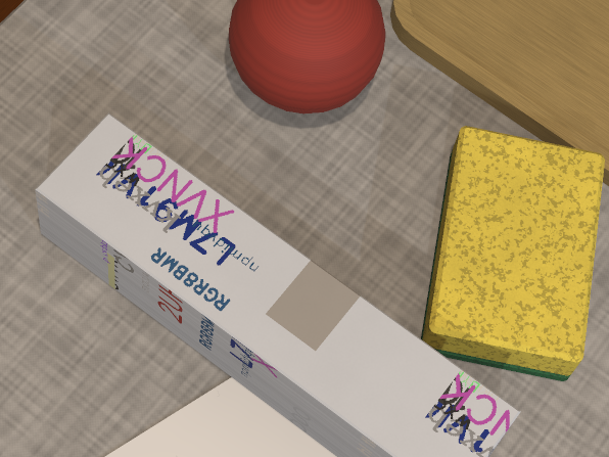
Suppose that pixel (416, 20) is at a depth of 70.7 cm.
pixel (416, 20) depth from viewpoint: 70.7 cm
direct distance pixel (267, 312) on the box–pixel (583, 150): 16.5 cm
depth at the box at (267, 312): 60.2 cm
